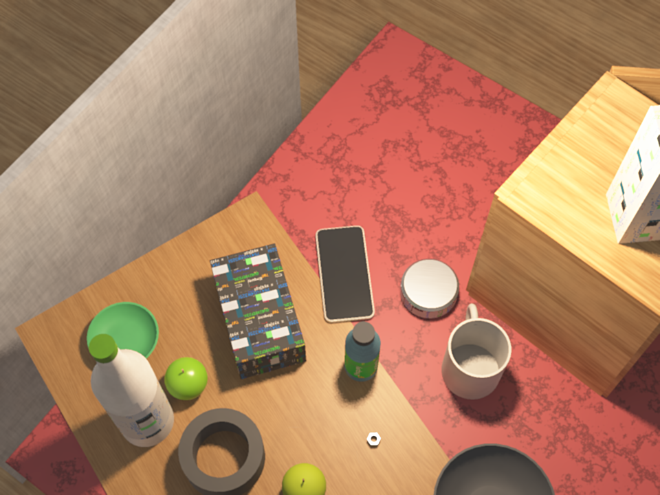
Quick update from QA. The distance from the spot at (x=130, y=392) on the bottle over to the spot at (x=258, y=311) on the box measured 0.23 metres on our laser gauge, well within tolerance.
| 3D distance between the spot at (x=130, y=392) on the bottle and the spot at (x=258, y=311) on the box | 0.23 metres. |
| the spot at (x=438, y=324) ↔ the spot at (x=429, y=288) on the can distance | 0.05 metres. |
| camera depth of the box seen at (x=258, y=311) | 1.26 metres. |
